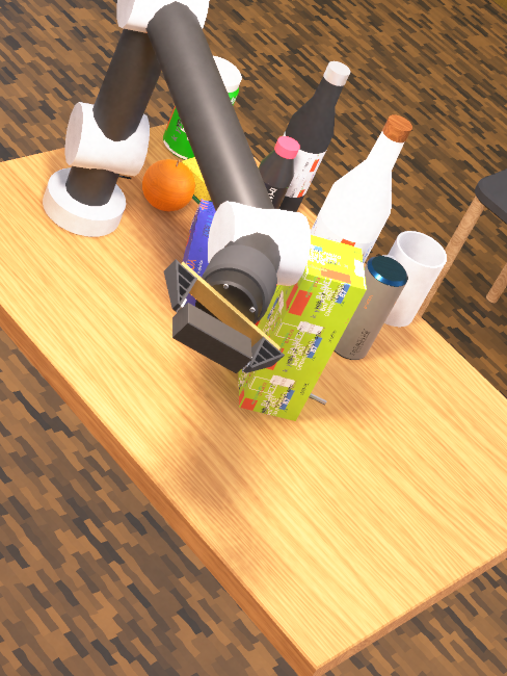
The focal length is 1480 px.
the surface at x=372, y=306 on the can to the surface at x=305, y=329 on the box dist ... 0.2 m
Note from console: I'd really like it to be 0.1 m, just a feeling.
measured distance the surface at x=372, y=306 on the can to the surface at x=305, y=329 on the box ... 0.2 m
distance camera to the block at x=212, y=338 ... 1.3 m
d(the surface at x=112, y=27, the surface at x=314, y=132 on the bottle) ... 2 m
